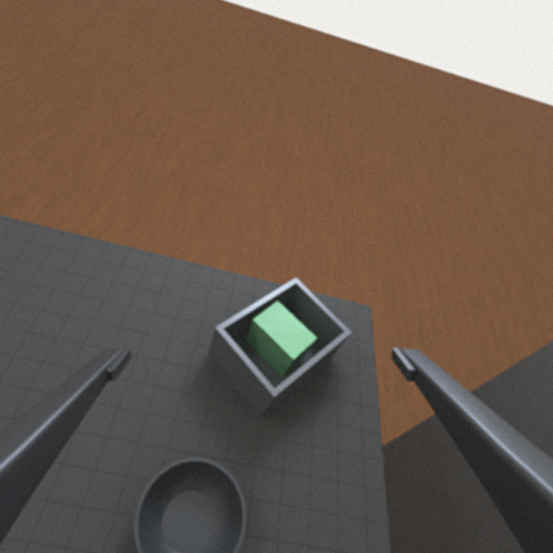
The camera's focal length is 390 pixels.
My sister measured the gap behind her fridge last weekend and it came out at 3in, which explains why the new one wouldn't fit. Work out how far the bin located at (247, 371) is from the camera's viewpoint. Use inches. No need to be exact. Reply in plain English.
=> Along the camera's viewing axis, the bin located at (247, 371) is 17in out.
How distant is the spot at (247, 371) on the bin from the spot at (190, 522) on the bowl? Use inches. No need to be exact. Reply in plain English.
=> From the spot at (190, 522) on the bowl to the spot at (247, 371) on the bin it is 6in.
